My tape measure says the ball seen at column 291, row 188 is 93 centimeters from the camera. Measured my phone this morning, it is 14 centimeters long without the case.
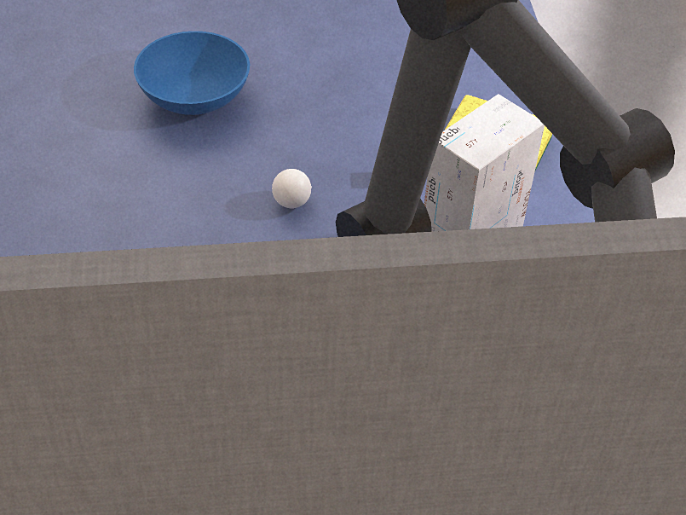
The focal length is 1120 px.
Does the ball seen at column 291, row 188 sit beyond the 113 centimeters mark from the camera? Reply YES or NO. NO
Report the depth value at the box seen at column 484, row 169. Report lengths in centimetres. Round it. Roughly 81 centimeters
